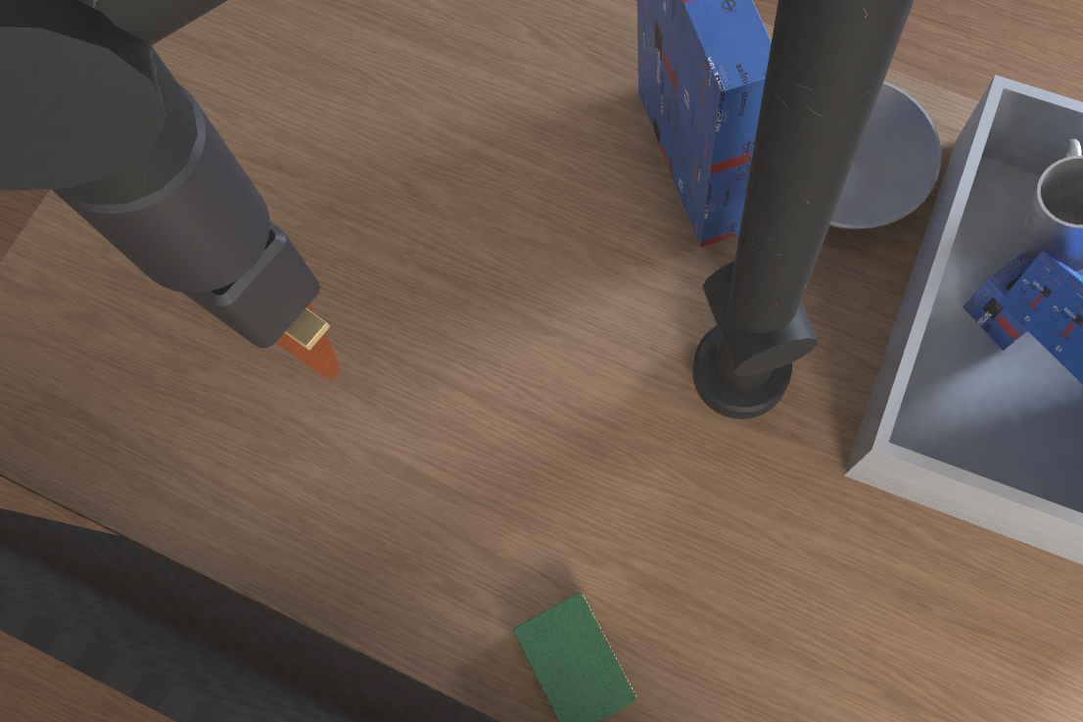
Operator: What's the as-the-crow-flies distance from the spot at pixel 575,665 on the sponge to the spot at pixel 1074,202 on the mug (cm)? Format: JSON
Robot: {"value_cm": 64.4}
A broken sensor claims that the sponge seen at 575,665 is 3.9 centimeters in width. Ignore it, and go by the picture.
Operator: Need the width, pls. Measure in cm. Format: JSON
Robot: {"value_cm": 7.2}
